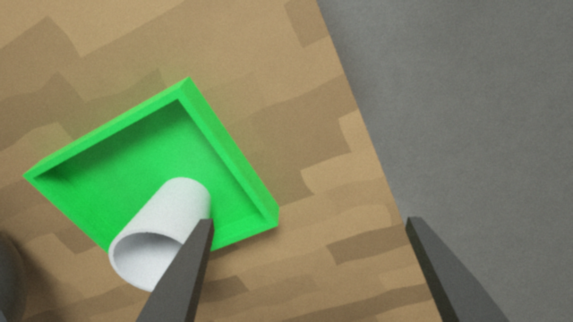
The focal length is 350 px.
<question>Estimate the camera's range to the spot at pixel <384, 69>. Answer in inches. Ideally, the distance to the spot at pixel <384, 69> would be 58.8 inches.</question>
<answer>43.2 inches</answer>
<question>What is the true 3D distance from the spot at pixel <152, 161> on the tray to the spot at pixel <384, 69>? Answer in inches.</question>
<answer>37.3 inches</answer>
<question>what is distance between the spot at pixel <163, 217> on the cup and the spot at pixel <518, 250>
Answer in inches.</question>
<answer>65.8 inches</answer>
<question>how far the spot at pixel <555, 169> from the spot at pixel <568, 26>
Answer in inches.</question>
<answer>20.4 inches</answer>
